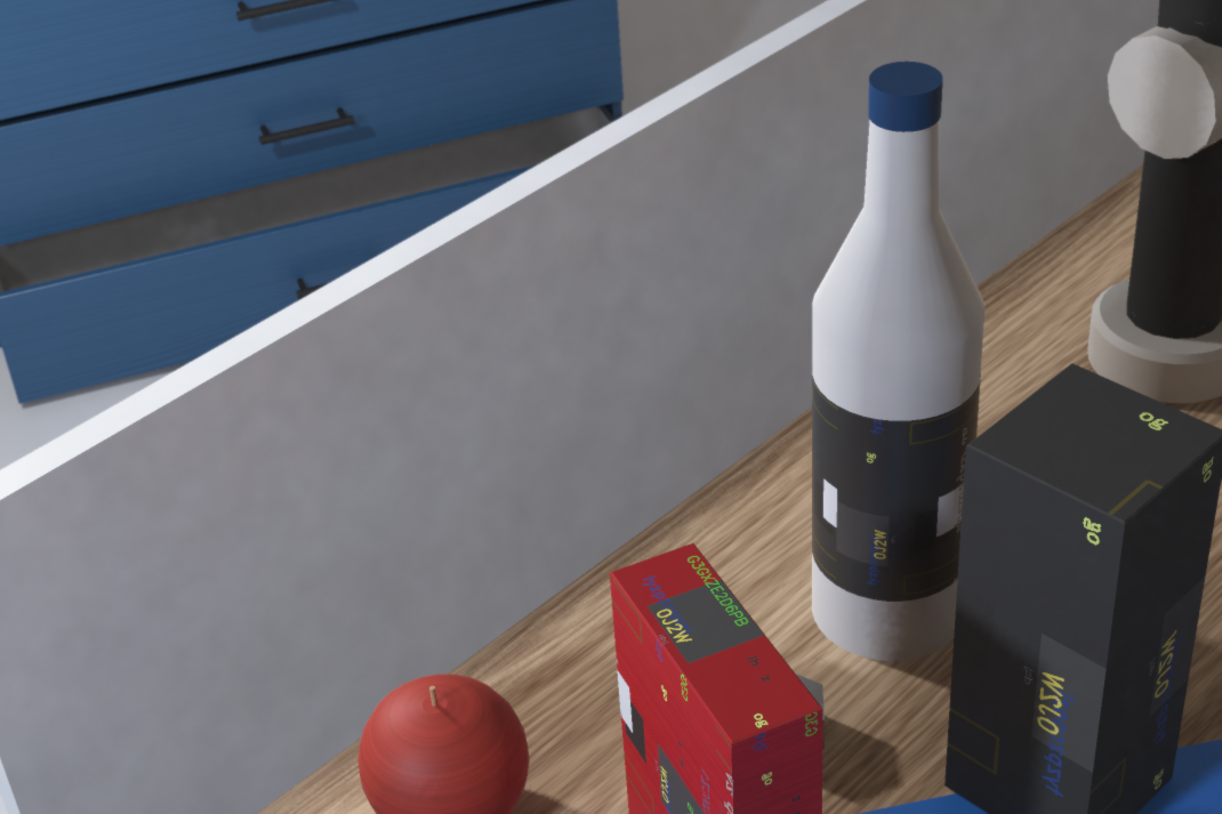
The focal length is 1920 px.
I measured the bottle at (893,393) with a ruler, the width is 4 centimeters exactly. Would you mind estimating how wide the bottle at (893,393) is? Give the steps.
Real size = 4.0 cm, as given
No estimate is needed, so the answer is 4.0 cm.
